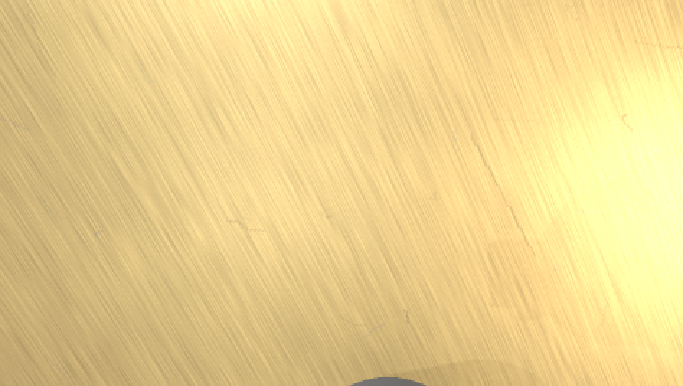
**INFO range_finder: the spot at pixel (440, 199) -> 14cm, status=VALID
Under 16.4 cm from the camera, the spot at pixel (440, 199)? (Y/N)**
Y

